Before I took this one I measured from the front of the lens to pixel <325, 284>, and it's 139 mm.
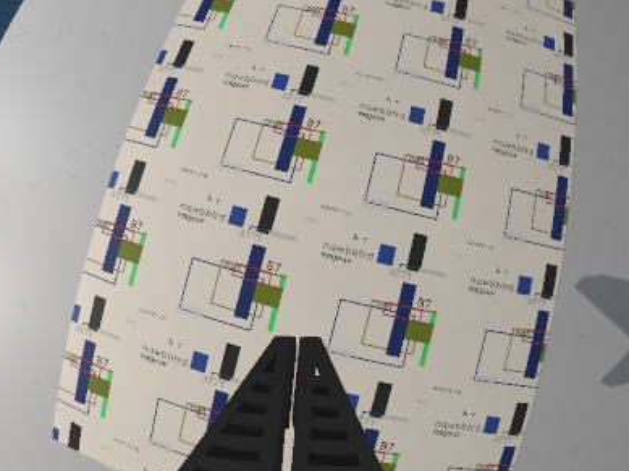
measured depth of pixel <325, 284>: 139 mm
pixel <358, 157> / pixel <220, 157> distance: 47 mm
